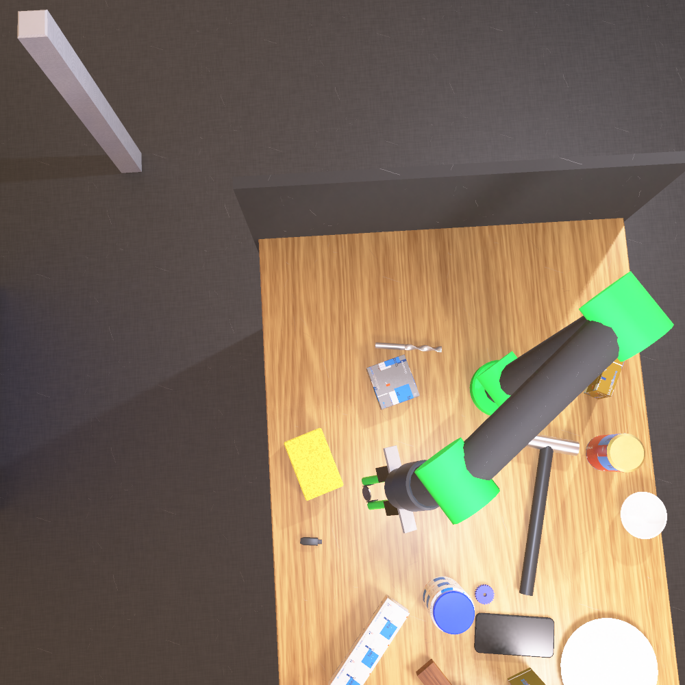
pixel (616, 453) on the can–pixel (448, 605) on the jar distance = 1.3 ft
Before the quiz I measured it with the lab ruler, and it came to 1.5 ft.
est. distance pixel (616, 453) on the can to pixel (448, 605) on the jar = 1.5 ft
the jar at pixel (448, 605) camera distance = 4.8 ft
